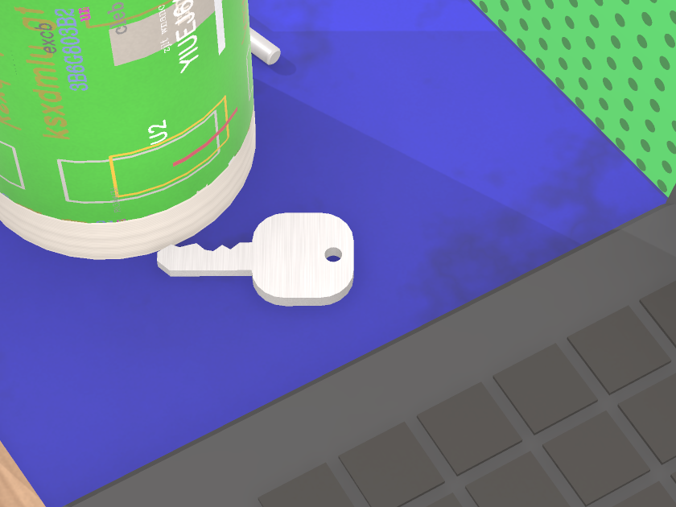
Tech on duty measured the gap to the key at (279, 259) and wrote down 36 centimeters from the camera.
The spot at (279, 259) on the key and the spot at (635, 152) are 45 centimeters apart.
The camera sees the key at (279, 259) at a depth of 36 centimeters.
